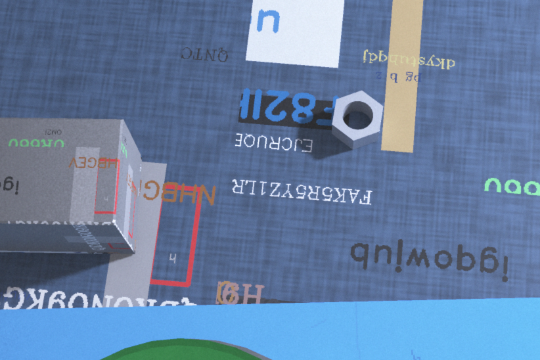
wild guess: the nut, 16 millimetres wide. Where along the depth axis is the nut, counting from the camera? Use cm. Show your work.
Physical size ≈ 1.9 cm
Edge pixels: (334, 116), (380, 123)
Size in pixels = √((380 − 334)² + (123 − 116)²) = 47 px
Focal length ≈ 970 px
Depth = focal length × physical size / size in pixels = 970 × 1.9 / 47 = 39.2 cm
